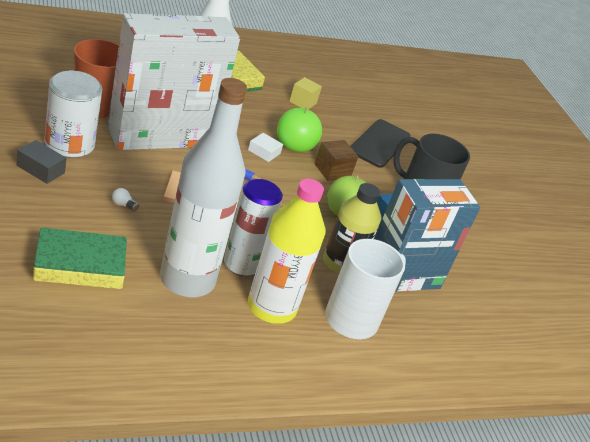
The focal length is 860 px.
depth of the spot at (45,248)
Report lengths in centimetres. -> Approximately 108.6 centimetres.
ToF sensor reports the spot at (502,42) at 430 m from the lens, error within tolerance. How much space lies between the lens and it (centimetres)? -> 430 m can't be right. It looks like about 434.3 centimetres.
